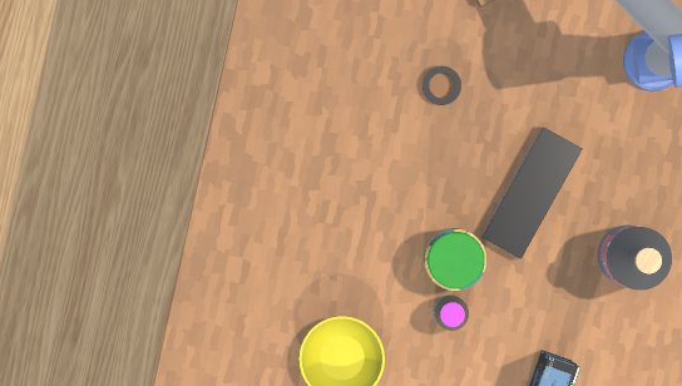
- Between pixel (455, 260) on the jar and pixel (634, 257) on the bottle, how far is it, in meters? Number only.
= 0.26
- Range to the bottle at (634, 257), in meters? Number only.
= 3.69
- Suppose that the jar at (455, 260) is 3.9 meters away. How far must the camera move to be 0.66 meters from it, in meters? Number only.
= 3.24
